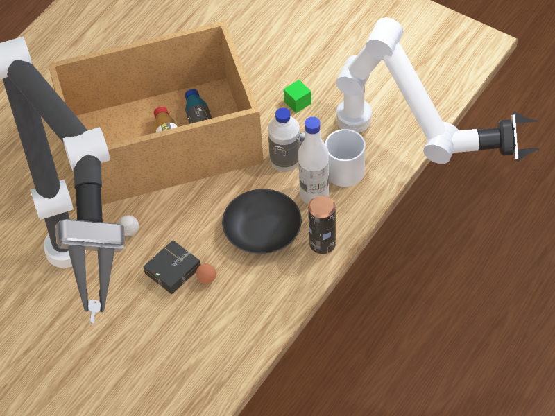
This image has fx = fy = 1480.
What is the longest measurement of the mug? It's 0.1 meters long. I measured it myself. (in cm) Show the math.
Physical span ≈ 10.0 cm (from the question)
So the length is 10.0 cm.
